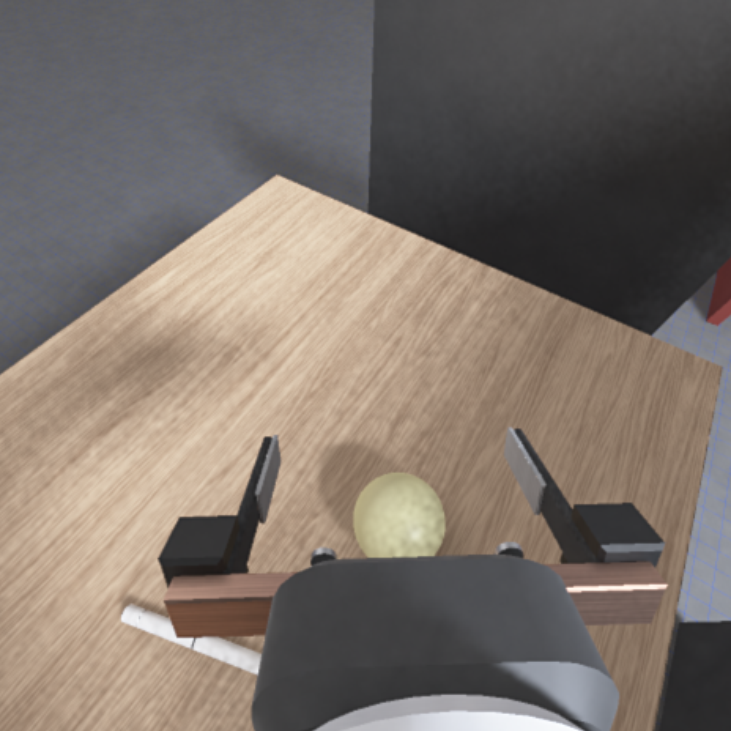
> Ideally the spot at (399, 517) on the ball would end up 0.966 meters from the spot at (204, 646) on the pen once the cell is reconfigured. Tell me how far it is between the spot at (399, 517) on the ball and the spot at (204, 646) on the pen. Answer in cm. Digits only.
13.4
